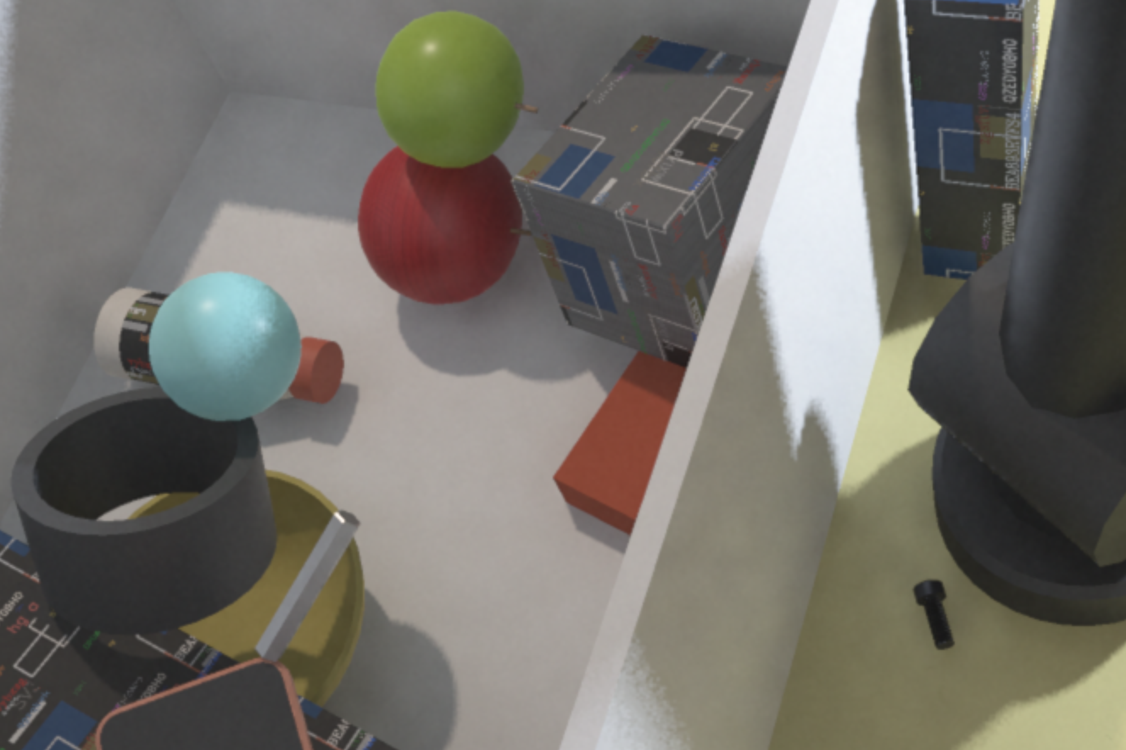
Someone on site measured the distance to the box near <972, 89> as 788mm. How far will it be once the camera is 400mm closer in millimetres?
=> 388
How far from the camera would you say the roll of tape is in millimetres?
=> 736
